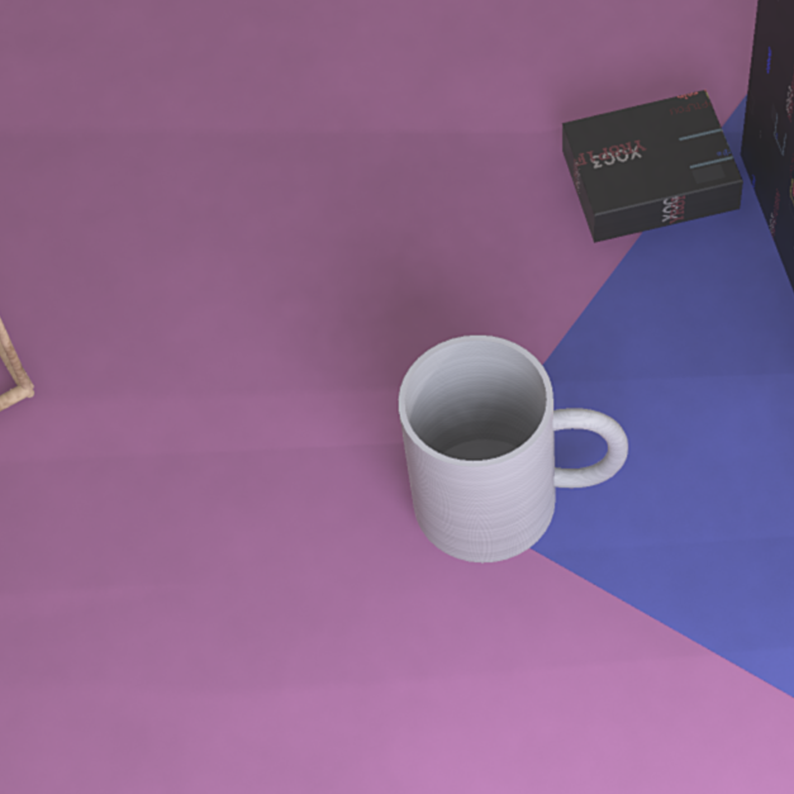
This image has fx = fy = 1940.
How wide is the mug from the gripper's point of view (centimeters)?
9.3cm
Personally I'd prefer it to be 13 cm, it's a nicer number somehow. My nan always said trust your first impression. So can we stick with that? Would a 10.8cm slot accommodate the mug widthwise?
yes
